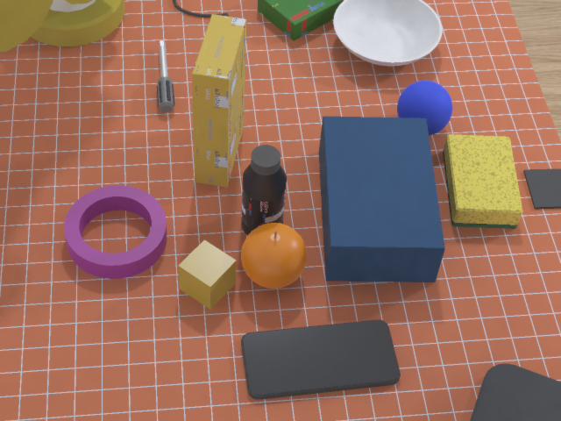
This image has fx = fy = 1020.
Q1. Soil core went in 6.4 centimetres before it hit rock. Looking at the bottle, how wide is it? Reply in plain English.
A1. Width-wise, the bottle comes in at 4 centimetres.

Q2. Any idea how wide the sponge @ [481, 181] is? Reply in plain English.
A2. The sponge @ [481, 181] has a width of 8 centimetres.

